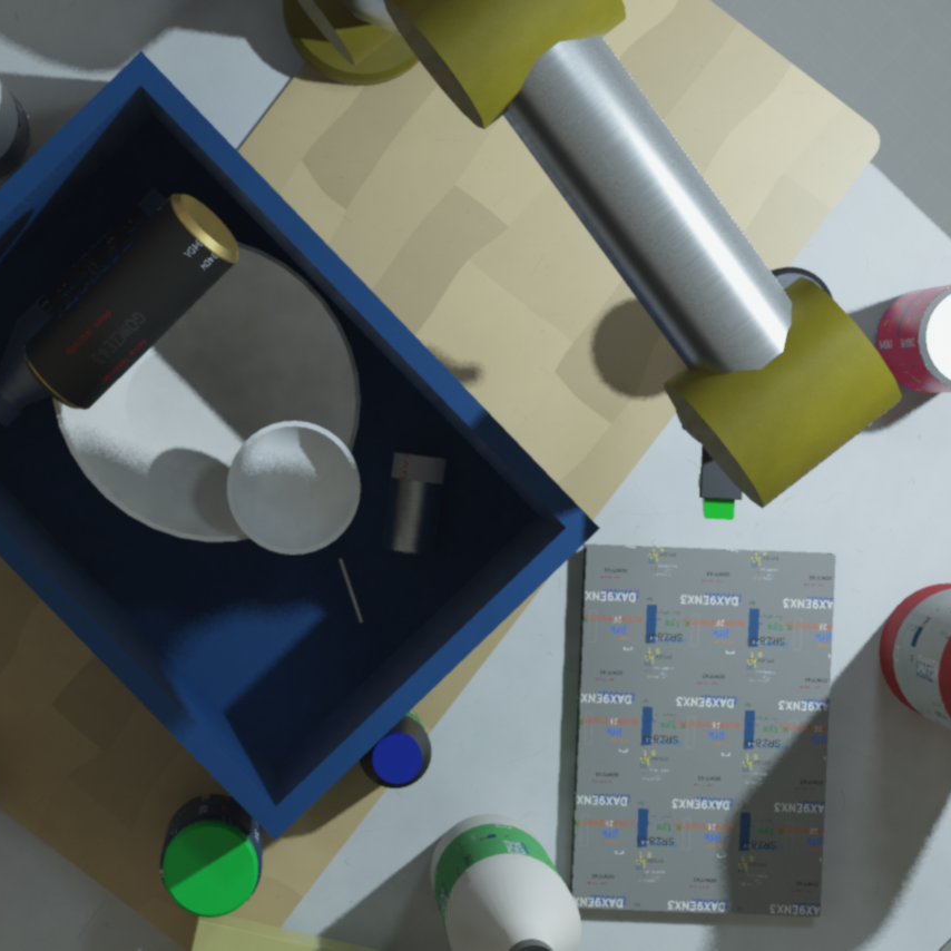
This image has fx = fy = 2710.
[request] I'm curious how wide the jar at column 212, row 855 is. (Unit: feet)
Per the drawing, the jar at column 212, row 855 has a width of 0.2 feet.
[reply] 0.2 feet
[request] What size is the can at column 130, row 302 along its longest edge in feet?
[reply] 0.5 feet
